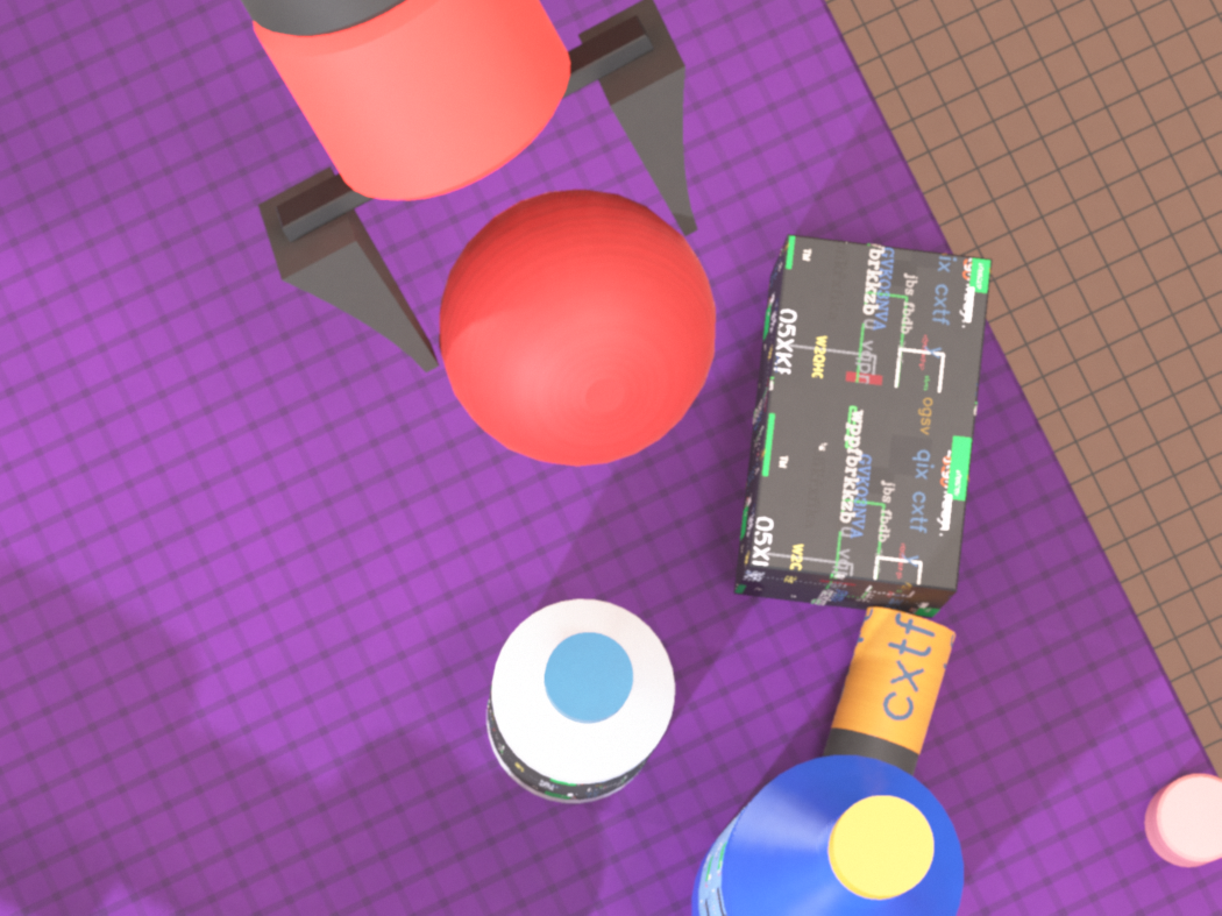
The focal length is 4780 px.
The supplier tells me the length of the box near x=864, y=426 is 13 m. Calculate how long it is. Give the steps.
13 m can't be right, so I'll go by the picture.
Distance from the camera: about 169.9 cm
Edges: (843, 607), (884, 246)
Size in pixels = sqrt((884 - 843)^2 + (607 - 246)^2) = 363 px
Actual size = distance from the camera * size in pixels / focal length = 169.9 * 363 / 4780 = 12.9 cm
